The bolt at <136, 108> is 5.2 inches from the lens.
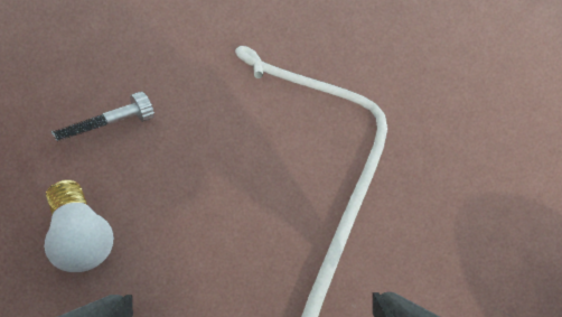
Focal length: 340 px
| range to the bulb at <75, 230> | 3.4 inches. |
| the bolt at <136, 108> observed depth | 5.2 inches. |
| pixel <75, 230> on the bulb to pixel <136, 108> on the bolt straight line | 2.3 inches. |
